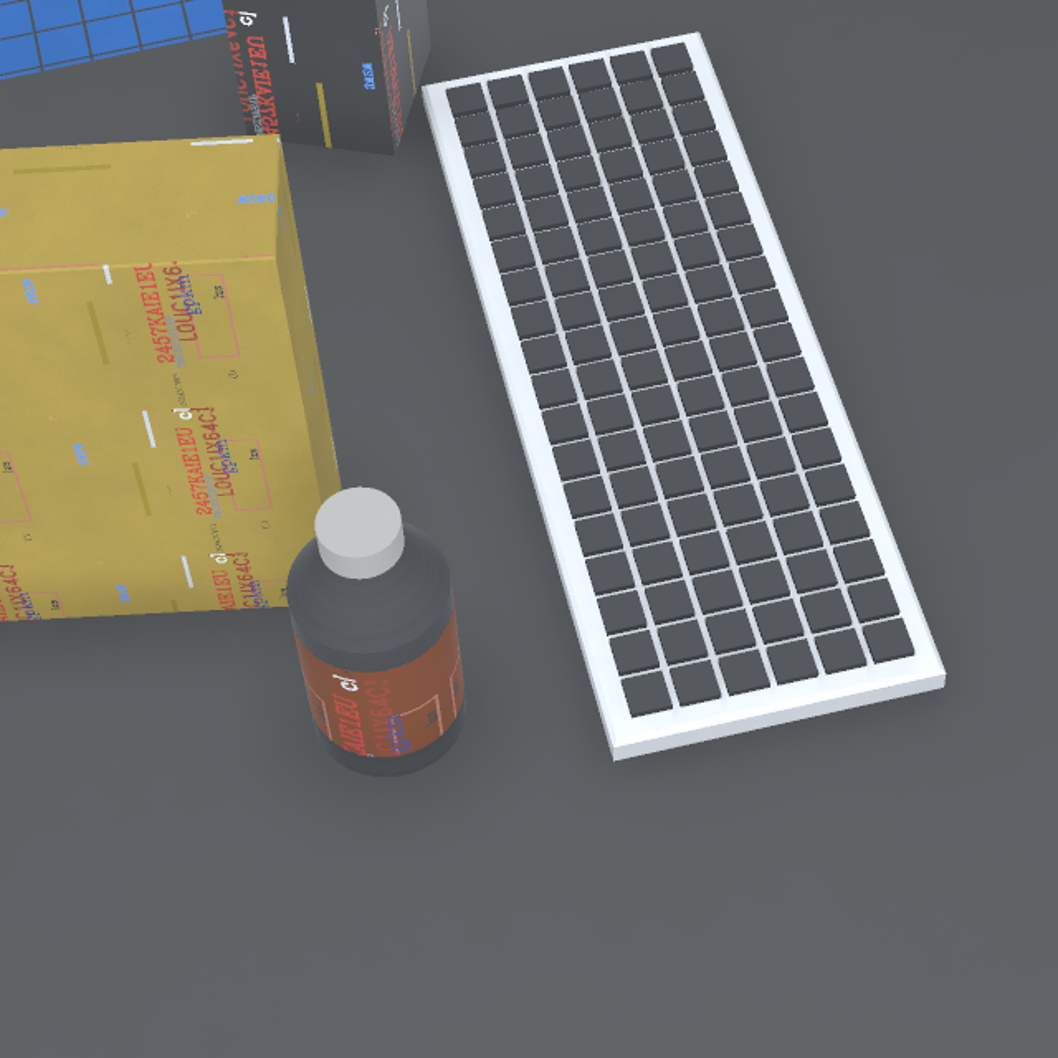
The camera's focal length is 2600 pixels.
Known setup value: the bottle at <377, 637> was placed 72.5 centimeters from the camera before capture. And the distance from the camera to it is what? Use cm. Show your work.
Depth = 72.5 cm (given)
No estimate is needed, so the answer is 72.5 cm.
